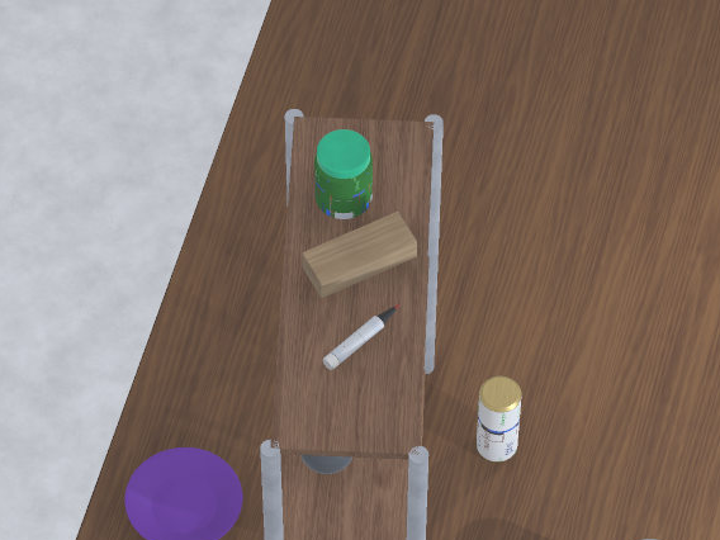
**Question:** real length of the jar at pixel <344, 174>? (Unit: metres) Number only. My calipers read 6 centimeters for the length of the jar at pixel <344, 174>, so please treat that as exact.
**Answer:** 0.06

